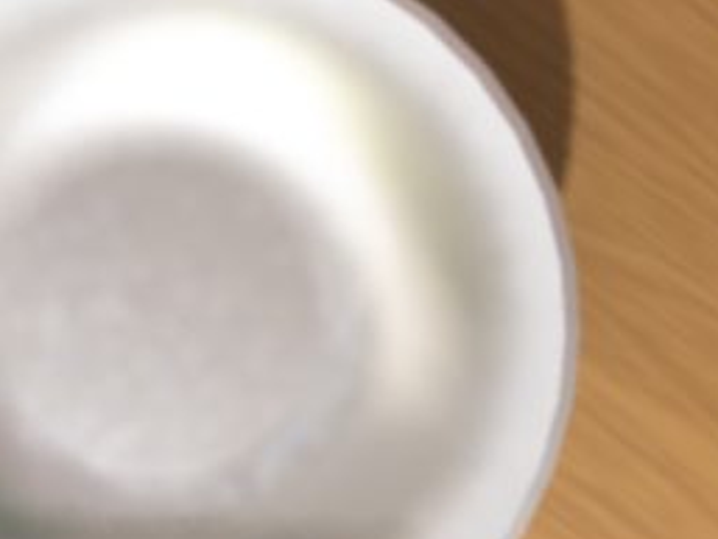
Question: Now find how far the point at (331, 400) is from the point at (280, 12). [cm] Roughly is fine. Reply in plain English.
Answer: The direct distance between the point at (280, 12) and the point at (331, 400) works out to 9 centimeters.

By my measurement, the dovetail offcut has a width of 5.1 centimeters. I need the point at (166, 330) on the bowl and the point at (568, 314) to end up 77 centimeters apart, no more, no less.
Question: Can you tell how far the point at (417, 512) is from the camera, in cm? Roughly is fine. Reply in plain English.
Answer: The scene depth at the point at (417, 512) is 40 centimeters.

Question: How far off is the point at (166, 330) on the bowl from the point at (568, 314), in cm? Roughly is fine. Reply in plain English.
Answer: The straight-line distance between the point at (166, 330) on the bowl and the point at (568, 314) is 8 centimeters.

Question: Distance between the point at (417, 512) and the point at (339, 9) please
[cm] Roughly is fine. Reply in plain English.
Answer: The Euclidean distance from the point at (417, 512) to the point at (339, 9) measures 11 centimeters.

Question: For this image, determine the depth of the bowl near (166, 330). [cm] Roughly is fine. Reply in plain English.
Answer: Relative to the camera, the bowl near (166, 330) sits at a depth of 40 centimeters.

